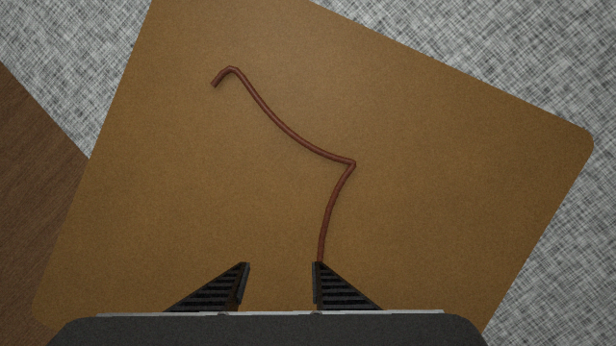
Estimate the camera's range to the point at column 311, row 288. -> Its depth is about 298 mm.
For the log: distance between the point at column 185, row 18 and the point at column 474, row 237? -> Around 342 mm.
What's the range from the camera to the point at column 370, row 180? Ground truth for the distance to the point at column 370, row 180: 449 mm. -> The camera is 449 mm from the point at column 370, row 180.
